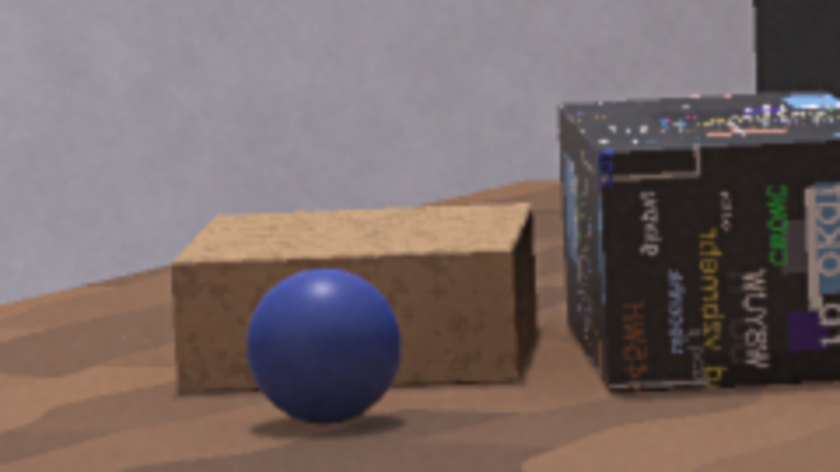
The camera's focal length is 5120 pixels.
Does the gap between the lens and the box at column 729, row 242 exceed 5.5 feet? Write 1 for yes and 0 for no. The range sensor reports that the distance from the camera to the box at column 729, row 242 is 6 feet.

1

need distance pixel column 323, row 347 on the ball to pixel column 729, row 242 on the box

0.5 feet

